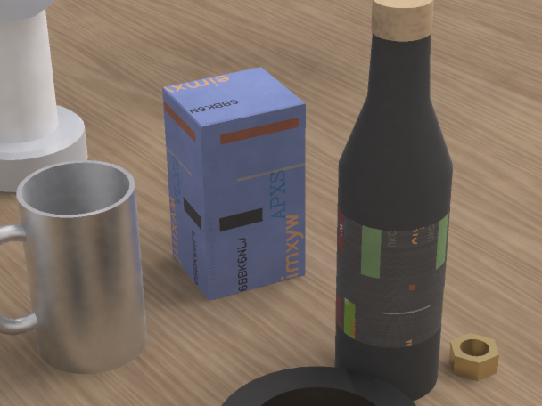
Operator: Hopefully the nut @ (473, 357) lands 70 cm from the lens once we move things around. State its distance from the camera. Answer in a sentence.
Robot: The depth of the nut @ (473, 357) is 71.2 cm.
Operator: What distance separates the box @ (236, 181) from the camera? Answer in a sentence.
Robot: The range from the camera to the box @ (236, 181) is 75.5 cm.
